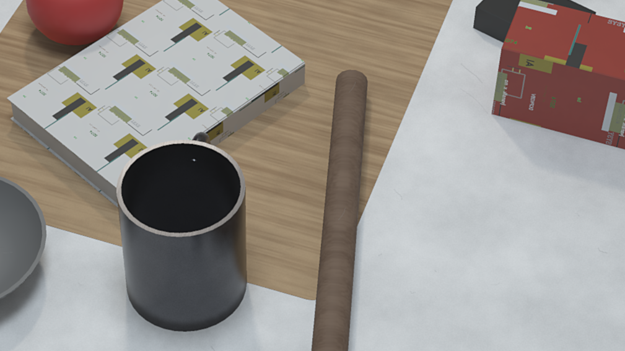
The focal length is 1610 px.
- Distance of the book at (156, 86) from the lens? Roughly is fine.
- 124 cm.
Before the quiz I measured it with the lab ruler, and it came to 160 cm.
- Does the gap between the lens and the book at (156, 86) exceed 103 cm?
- Yes.
